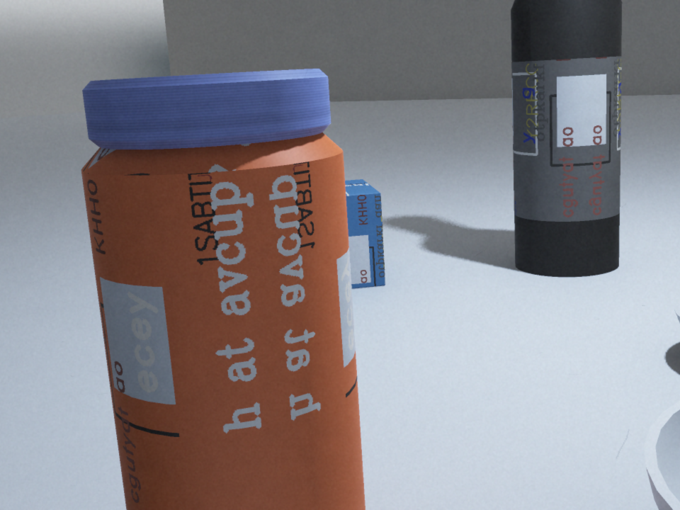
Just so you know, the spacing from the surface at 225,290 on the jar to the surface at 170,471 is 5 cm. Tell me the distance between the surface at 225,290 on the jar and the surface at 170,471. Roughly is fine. 5 cm
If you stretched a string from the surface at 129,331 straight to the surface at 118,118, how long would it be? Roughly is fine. 5 cm
